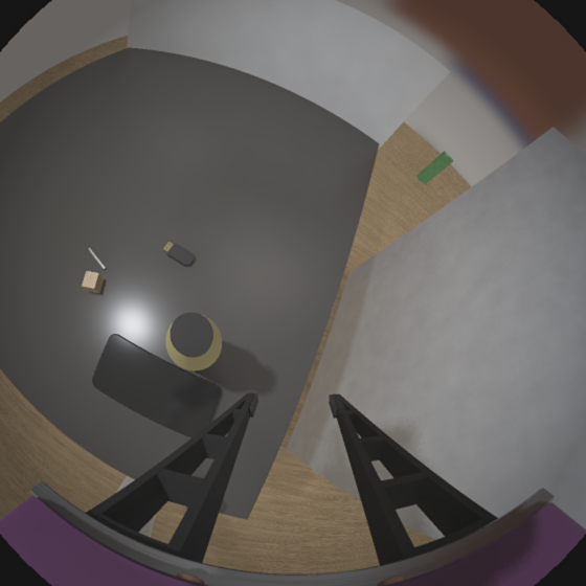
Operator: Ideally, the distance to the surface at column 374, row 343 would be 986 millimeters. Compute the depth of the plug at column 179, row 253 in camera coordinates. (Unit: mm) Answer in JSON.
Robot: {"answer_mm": 294}
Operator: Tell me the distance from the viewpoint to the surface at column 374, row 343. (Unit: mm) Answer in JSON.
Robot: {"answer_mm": 803}
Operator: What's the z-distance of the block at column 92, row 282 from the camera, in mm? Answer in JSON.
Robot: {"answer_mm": 223}
